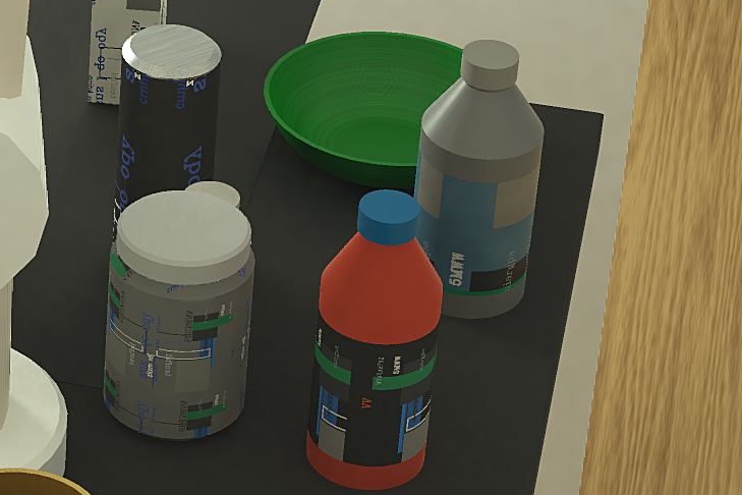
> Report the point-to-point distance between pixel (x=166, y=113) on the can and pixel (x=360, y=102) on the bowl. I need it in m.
roughly 0.24 m
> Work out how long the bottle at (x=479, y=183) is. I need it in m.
It's 0.16 m long.
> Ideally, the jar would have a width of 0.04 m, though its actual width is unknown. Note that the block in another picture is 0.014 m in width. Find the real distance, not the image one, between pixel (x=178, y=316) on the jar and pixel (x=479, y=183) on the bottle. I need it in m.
They're about 0.2 m apart.
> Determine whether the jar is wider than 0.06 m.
Yes.
